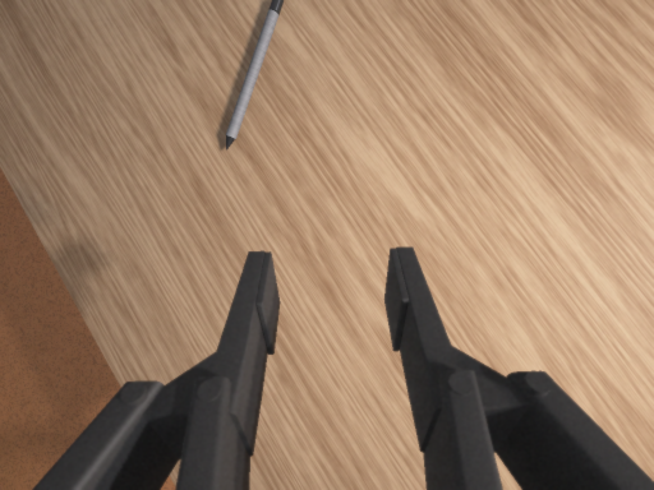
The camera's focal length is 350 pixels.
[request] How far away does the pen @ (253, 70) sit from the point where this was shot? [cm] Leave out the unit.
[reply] 28.4
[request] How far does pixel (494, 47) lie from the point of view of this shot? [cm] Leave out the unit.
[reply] 24.7
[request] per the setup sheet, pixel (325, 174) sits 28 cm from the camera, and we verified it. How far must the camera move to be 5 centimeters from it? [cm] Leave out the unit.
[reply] 23
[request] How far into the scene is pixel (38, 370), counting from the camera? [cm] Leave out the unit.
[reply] 117.3
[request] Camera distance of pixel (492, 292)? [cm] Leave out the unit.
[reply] 25
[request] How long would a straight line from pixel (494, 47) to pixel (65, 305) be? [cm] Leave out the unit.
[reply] 135.7
